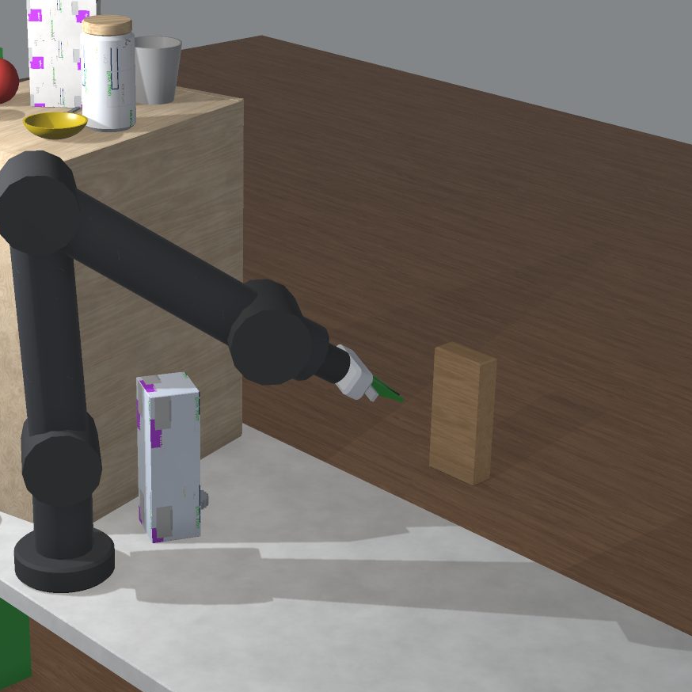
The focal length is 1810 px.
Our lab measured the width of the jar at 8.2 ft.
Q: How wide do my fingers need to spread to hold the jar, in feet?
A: I think there's been a mix-up: it looks like 0.2 ft, not 8.2 ft.
